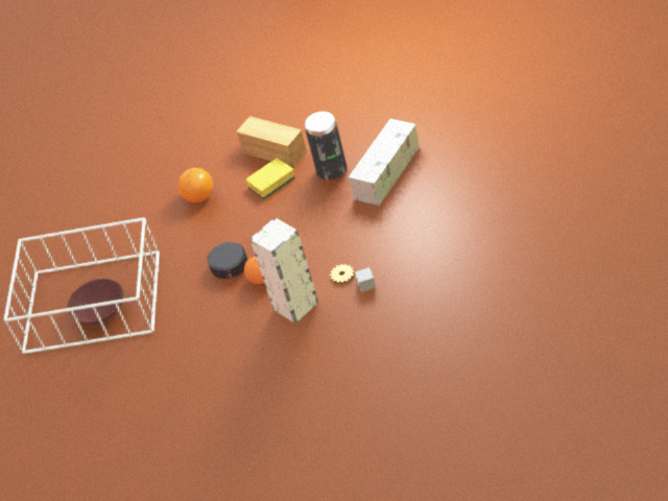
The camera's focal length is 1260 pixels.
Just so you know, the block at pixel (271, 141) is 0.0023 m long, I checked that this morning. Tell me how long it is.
I think there's been a mix-up: it looks like 0.17 m, not 0.0023 m.

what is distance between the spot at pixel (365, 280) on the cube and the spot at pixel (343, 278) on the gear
0.07 m

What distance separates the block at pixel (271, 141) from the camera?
2.92 m

